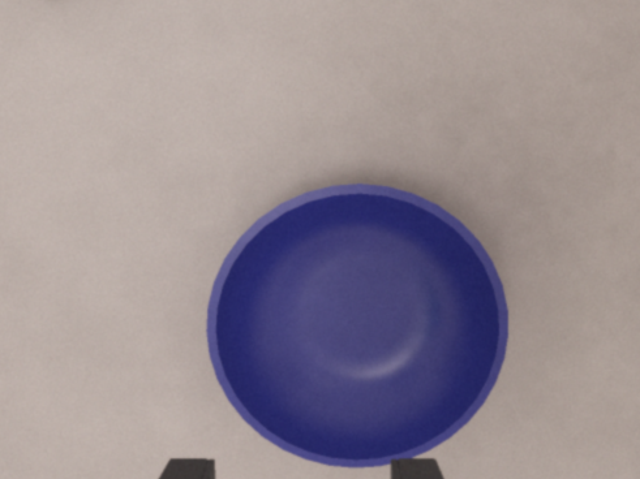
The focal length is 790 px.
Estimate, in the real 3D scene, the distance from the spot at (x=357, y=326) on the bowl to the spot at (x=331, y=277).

approximately 20 mm

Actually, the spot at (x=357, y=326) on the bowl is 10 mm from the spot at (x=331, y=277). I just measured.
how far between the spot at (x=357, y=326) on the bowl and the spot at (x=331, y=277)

10 mm

